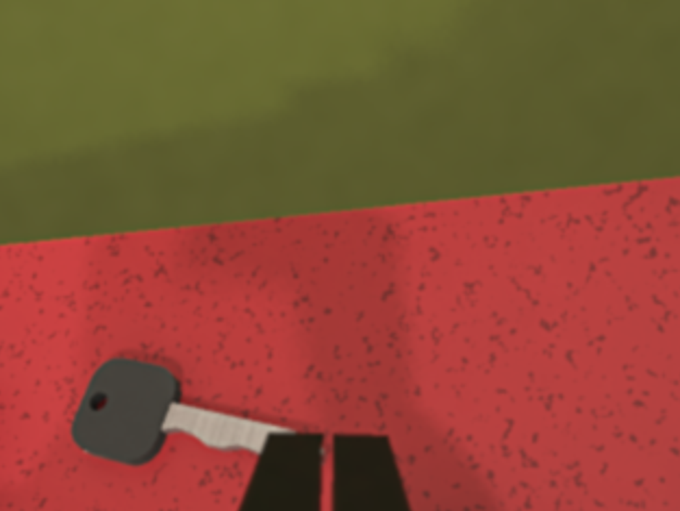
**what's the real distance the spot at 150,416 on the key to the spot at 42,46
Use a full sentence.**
Between the spot at 150,416 on the key and the spot at 42,46, the distance is 420 millimeters.

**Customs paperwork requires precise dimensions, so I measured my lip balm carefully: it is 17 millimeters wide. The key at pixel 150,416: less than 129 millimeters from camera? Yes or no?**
No

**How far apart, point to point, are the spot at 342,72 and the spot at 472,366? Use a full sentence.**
The vector from the spot at 342,72 to the spot at 472,366 has a length of 427 millimeters.

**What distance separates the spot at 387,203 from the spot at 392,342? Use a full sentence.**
The segment joining the spot at 387,203 and the spot at 392,342 has a length of 530 millimeters.

